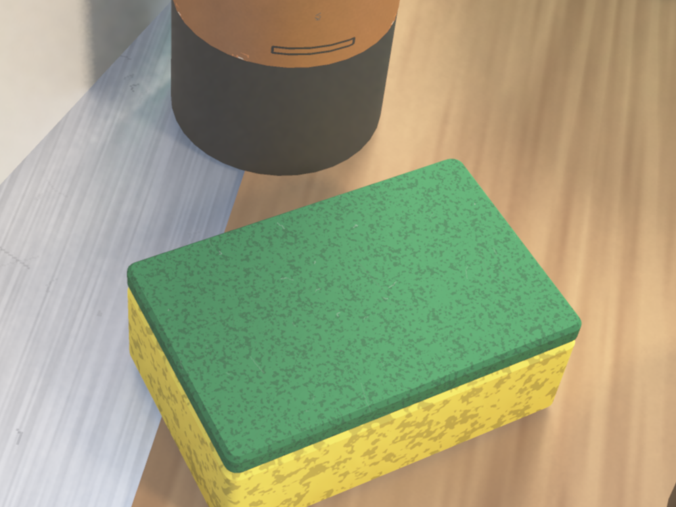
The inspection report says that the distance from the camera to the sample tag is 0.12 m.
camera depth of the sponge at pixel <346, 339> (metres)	0.313
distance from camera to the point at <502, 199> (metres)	0.39
